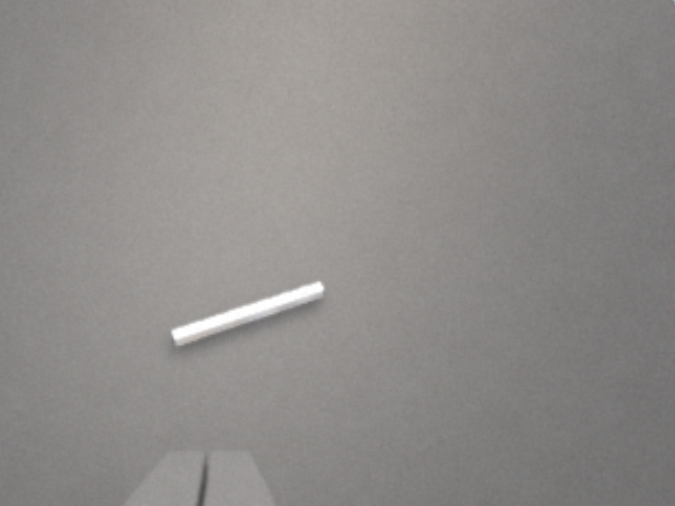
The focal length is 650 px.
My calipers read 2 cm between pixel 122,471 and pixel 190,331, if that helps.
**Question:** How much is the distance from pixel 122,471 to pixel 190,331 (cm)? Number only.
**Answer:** 2

